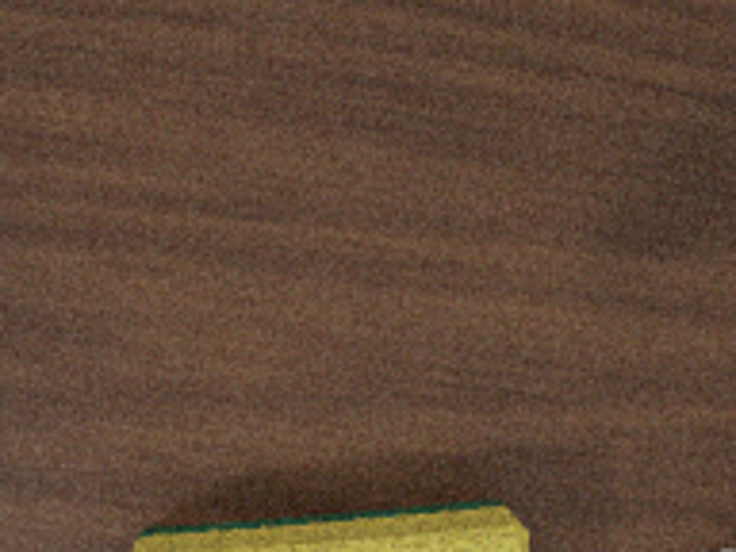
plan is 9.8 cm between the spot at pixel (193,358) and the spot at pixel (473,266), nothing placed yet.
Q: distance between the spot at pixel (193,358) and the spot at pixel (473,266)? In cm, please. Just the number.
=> 6.7
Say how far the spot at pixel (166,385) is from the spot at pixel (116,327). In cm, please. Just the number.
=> 1.7
